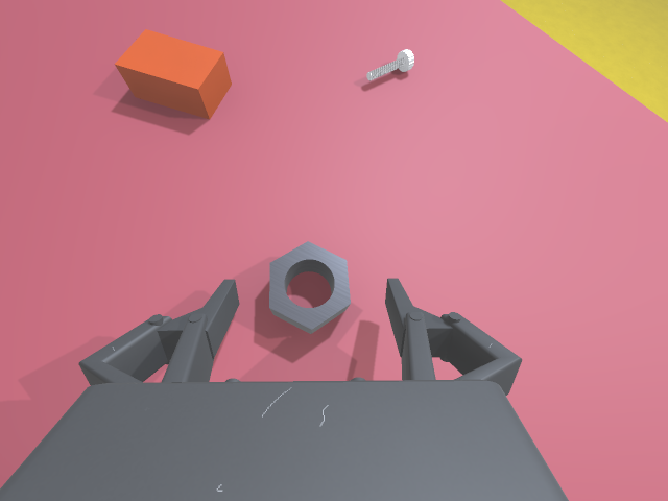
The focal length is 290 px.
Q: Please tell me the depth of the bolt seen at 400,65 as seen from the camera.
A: 22.6cm
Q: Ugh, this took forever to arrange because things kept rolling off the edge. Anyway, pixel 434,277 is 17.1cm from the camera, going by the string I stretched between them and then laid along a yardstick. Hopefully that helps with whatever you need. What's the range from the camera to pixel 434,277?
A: 17.1cm
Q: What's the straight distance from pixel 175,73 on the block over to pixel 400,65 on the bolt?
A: 16cm
